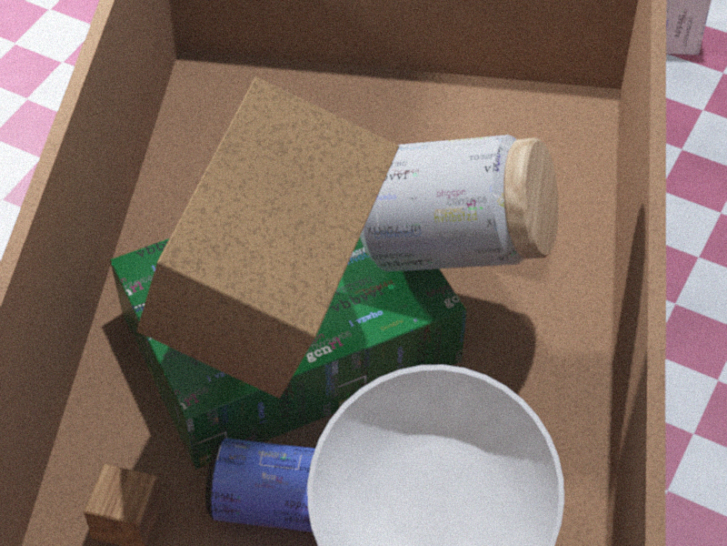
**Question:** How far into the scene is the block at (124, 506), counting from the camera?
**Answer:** Approx. 89.6 centimeters.

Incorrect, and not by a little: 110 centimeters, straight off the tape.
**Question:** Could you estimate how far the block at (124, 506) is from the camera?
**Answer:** 110 centimeters.

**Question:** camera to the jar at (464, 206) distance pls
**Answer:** Approx. 109.9 centimeters.

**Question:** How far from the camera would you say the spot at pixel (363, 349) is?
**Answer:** Approx. 115.3 centimeters.

